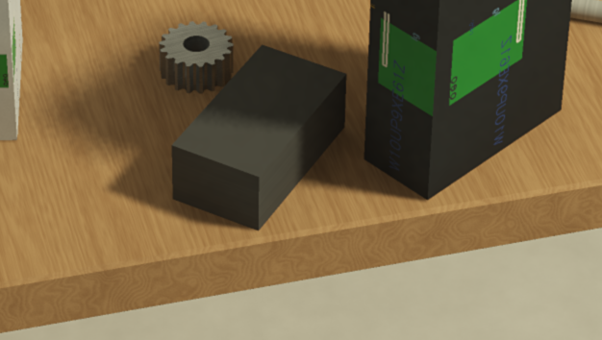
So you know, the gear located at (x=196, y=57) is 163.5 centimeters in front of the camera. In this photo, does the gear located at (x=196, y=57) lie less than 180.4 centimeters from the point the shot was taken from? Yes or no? yes
